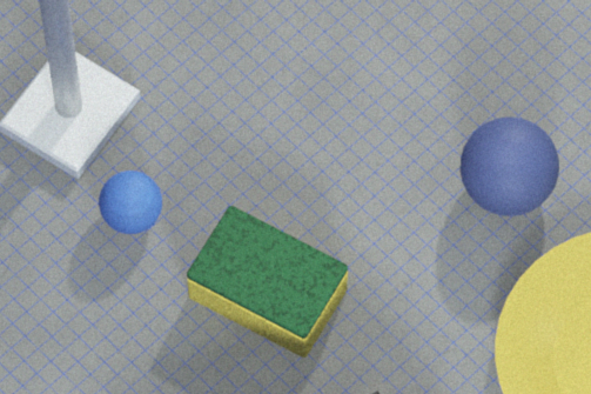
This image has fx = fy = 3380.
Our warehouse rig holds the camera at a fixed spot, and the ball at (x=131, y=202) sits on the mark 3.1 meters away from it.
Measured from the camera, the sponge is 3.1 meters away.
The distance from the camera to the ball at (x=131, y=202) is 3.1 meters.
